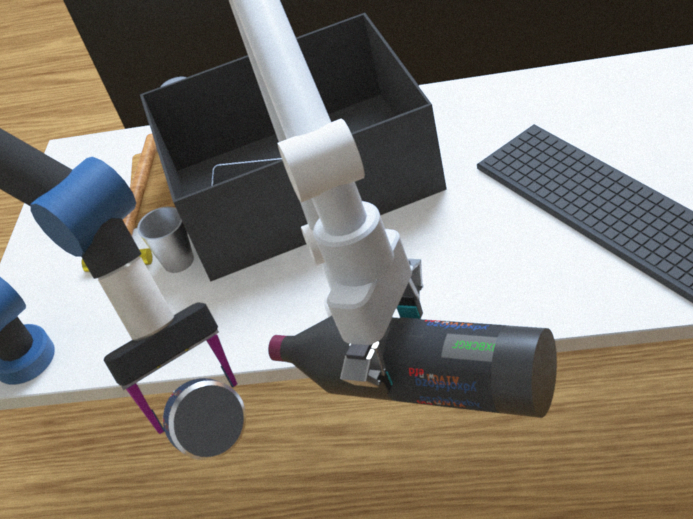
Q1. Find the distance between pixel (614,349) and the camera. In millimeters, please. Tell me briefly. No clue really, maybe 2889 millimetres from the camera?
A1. It's 2100 mm away.

